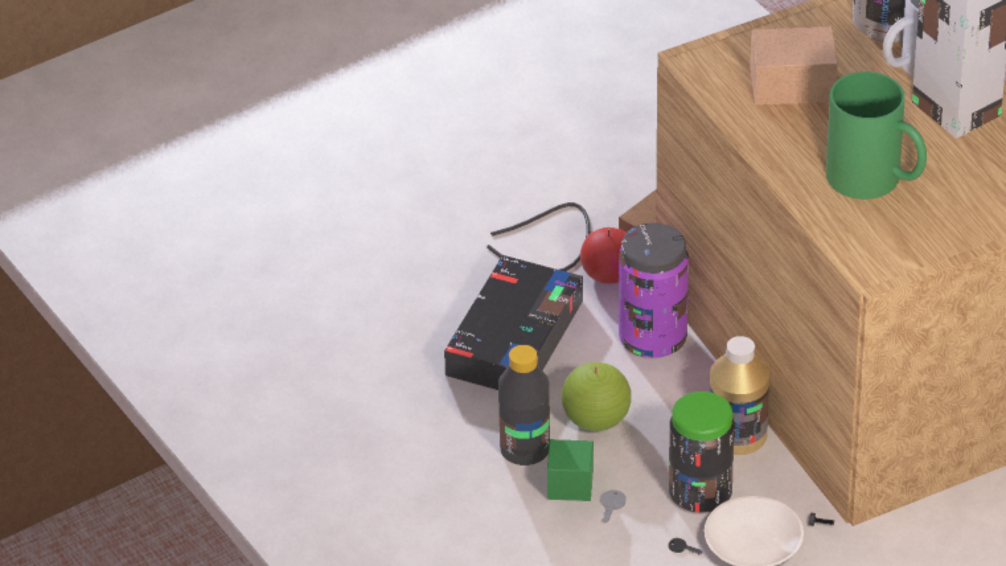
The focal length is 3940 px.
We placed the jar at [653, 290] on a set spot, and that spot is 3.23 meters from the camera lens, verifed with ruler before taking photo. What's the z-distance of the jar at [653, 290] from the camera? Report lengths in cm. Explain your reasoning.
Distance: about 323.0 cm (from the question)
There's nothing to calculate: the depth is 323.0 cm.
